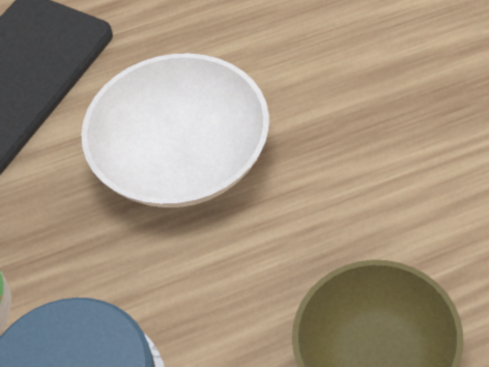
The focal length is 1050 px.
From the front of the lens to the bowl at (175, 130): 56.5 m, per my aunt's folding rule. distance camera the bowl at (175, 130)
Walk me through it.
56.5 m can't be right, so I'll go by the picture.
Actual size ≈ 10.0 cm
Opposite edges: (82, 130), (267, 130)
Size in the image = 267 − 82 = 185 px
Distance from the camera = focal length × actual size / size in the image = 1050 × 10.0 / 185 = 56.8 cm
